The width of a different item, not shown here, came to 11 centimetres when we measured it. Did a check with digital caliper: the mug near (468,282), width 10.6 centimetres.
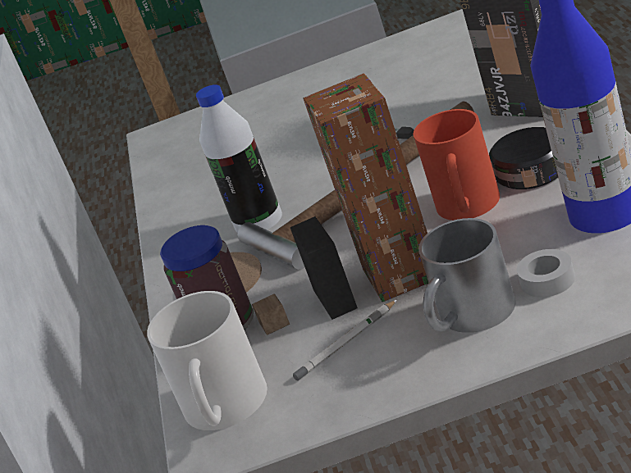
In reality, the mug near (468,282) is 10.6 centimetres wide.
